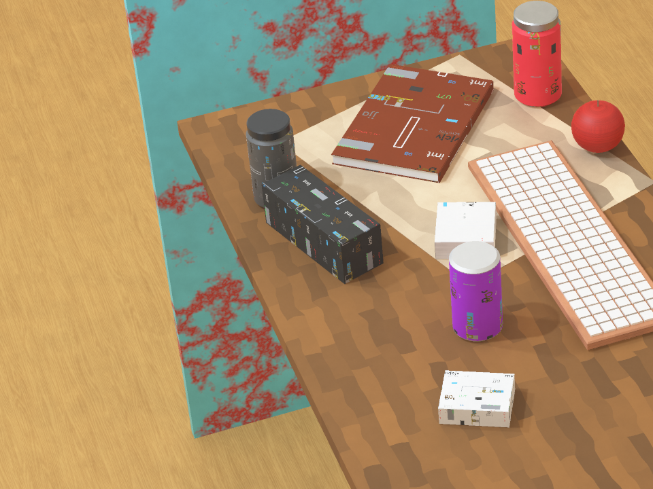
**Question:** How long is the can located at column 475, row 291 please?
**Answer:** 0.4 ft

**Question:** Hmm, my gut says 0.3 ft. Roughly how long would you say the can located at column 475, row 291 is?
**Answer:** 0.4 ft

